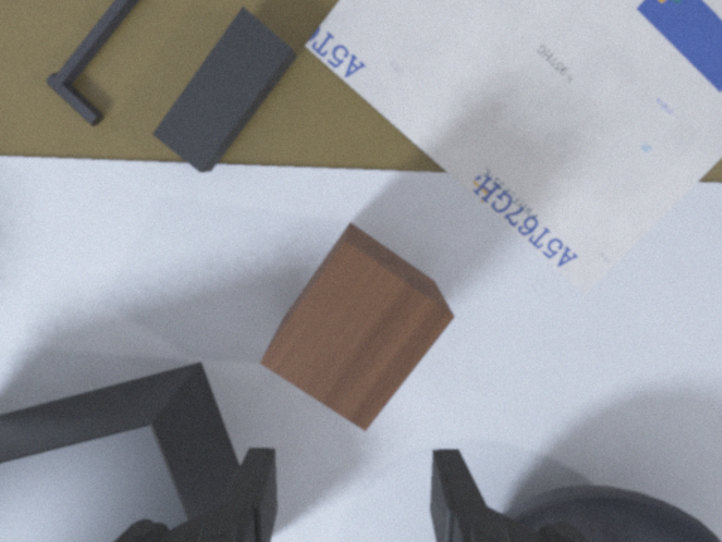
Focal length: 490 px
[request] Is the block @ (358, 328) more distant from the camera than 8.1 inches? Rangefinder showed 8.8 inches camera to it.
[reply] yes
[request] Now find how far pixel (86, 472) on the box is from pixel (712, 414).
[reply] 13.9 inches
